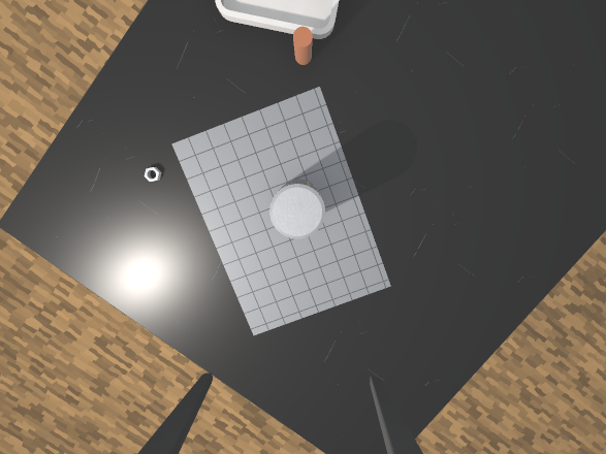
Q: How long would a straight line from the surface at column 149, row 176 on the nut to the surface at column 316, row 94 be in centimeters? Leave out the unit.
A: 27.1
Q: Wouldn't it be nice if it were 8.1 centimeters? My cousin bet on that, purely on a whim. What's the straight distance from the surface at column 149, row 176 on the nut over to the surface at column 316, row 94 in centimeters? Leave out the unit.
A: 27.1
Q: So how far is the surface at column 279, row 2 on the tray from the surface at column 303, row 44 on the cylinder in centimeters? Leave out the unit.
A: 11.7
